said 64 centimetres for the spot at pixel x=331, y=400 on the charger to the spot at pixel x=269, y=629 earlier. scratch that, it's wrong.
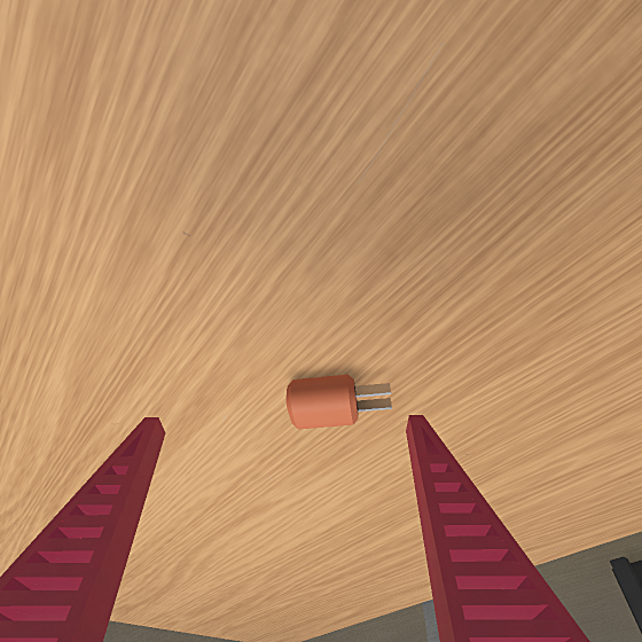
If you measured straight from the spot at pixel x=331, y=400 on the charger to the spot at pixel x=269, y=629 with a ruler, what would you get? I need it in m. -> 0.563 m.
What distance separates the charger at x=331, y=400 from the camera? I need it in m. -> 0.212 m.
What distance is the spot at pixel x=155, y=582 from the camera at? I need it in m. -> 0.461 m.
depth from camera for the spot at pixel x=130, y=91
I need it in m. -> 0.134 m.
